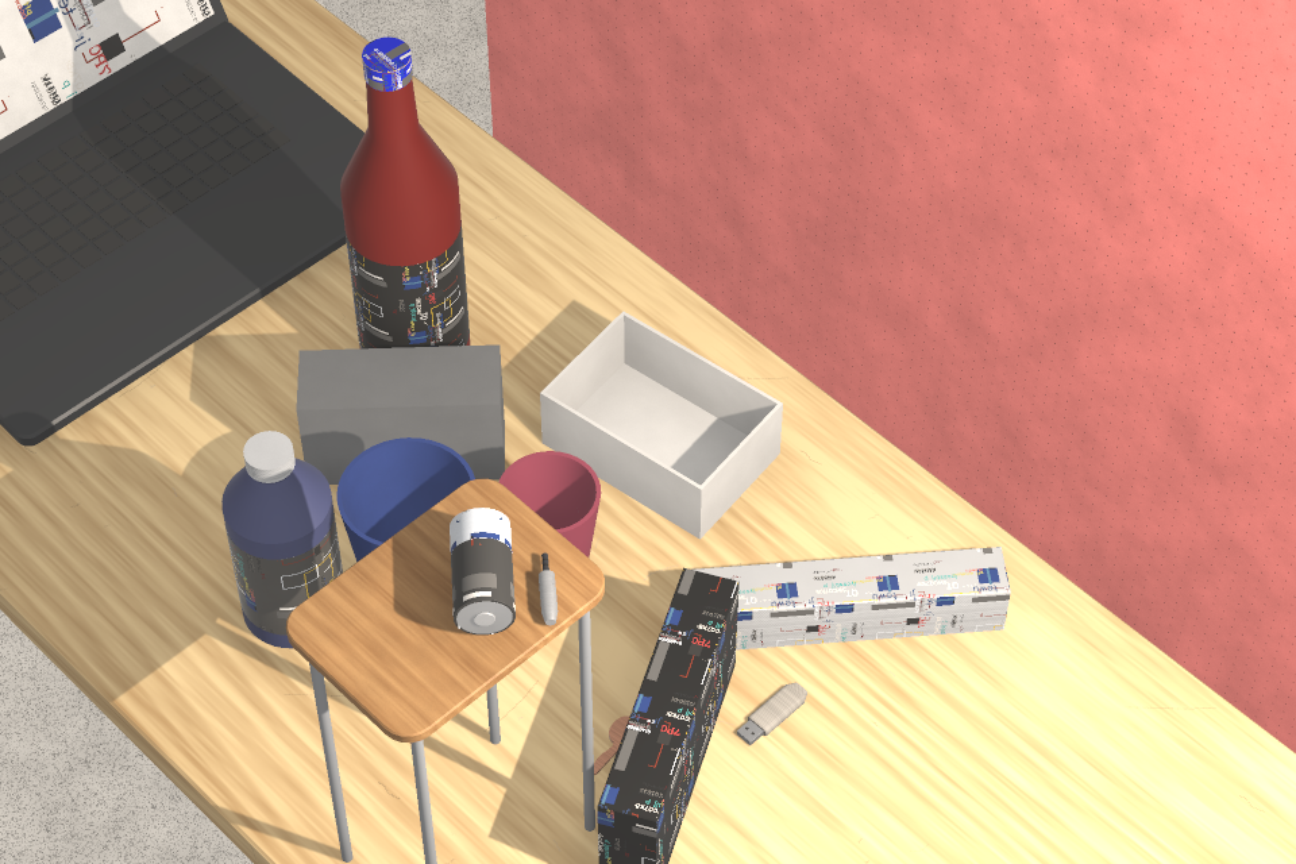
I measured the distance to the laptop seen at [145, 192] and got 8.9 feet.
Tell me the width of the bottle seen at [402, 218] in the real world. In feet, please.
0.3
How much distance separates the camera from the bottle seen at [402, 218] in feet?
7.7
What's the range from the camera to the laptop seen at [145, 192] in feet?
8.9
